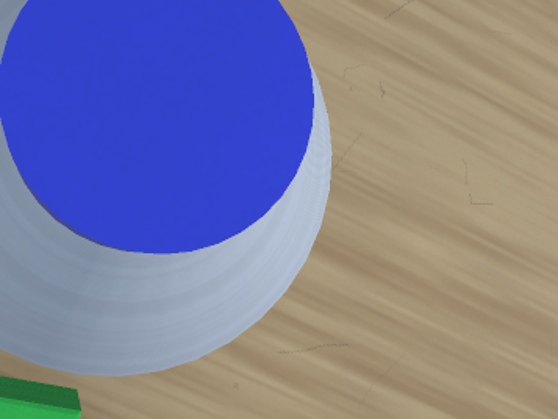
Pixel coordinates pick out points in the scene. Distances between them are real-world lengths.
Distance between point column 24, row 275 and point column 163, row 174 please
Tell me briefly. Approximately 36 mm.
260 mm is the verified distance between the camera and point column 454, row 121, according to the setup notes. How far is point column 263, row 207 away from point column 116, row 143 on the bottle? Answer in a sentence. It comes to 15 mm.
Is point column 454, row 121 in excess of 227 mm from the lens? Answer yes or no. yes
